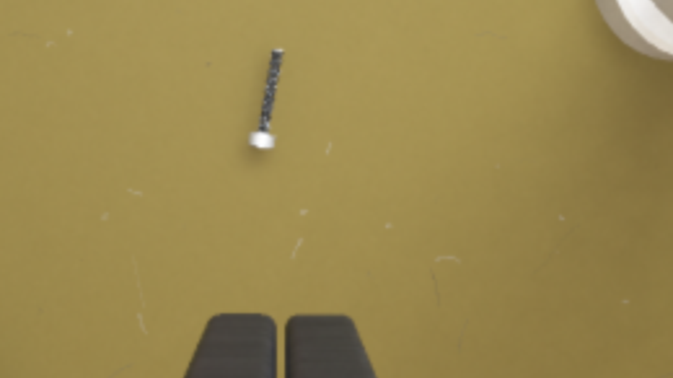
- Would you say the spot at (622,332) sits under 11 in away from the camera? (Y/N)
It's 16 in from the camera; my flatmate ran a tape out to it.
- N
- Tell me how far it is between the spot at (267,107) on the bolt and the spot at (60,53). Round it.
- 3 in
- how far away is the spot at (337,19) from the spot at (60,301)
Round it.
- 7 in
